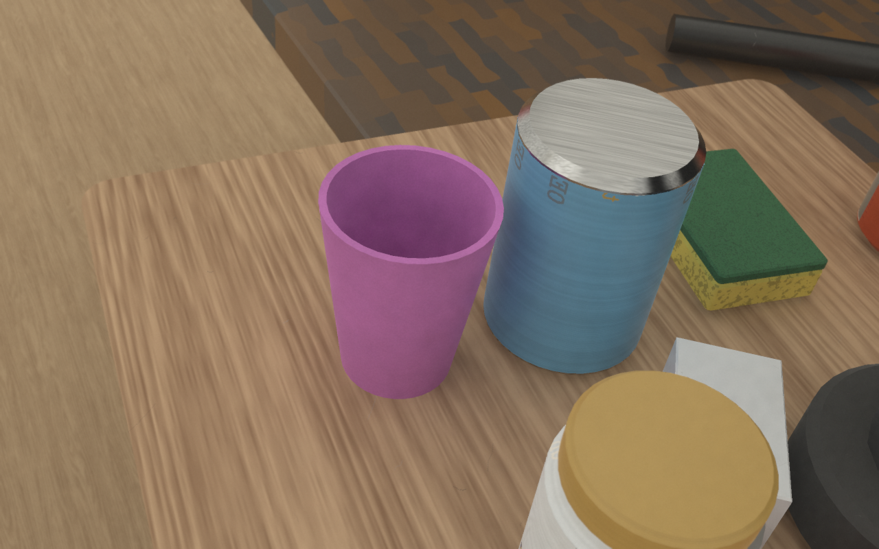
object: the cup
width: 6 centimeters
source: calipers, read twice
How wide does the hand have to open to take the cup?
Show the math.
Physical size = 6.0 cm, as given
Answer: 6.0 cm
